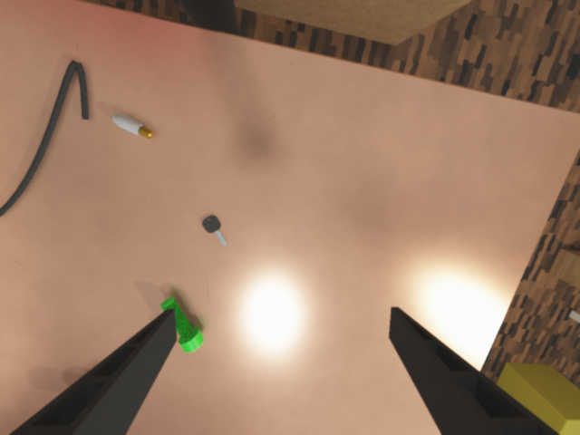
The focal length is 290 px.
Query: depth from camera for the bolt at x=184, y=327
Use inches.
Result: Around 15.5 inches
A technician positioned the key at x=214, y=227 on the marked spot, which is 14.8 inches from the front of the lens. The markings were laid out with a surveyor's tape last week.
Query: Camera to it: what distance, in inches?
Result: 14.8 inches
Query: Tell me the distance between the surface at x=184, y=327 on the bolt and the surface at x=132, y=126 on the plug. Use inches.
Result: Around 10.4 inches
